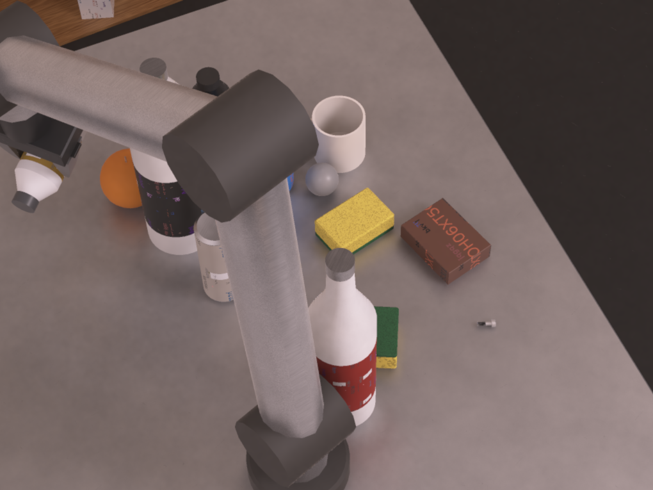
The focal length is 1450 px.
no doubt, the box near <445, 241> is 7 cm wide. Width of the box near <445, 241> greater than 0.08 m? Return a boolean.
false
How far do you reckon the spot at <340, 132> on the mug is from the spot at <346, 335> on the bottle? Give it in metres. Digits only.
0.34
